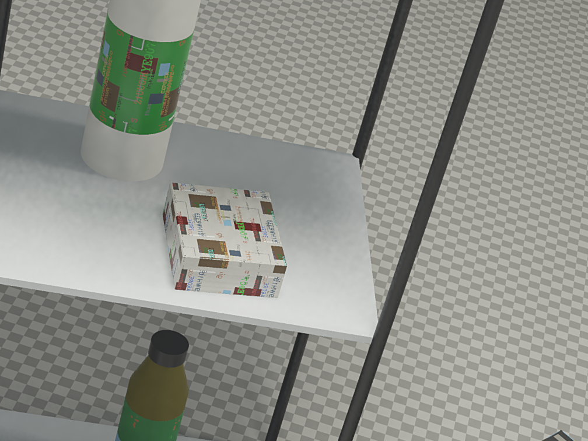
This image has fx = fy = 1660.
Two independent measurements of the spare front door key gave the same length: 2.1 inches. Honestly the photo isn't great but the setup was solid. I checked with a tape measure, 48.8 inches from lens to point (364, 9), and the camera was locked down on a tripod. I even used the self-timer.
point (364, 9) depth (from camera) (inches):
48.8
